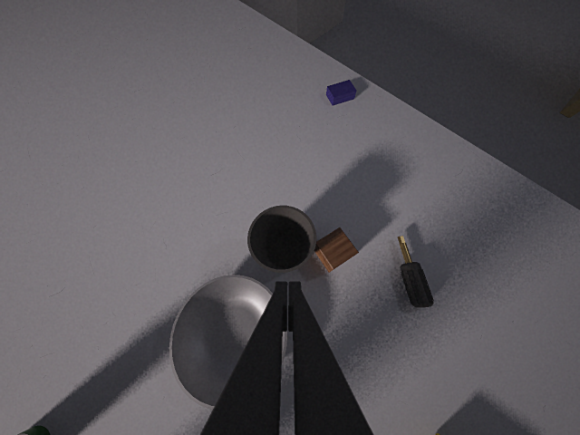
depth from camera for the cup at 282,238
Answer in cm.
Approx. 30.3 centimetres.

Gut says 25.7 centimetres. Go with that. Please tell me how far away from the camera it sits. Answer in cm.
Approx. 30.3 centimetres.

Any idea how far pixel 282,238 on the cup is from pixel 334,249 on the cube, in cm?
Approx. 8.2 centimetres.

